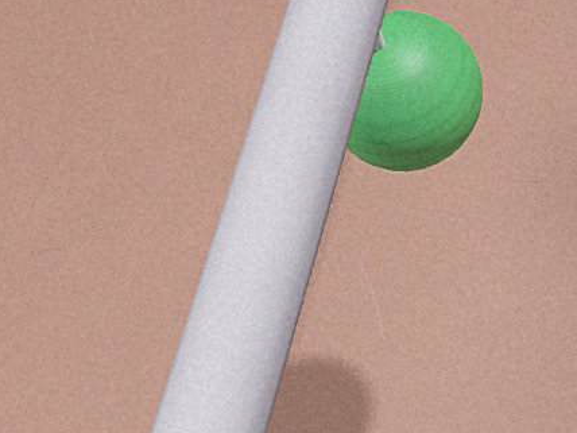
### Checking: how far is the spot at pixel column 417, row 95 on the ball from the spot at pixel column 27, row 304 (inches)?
9.9 inches

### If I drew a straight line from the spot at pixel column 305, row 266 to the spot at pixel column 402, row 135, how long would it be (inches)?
2.8 inches

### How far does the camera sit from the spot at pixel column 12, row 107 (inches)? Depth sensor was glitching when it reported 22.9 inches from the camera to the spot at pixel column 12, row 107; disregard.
23.5 inches

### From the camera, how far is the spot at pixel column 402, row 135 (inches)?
13.4 inches

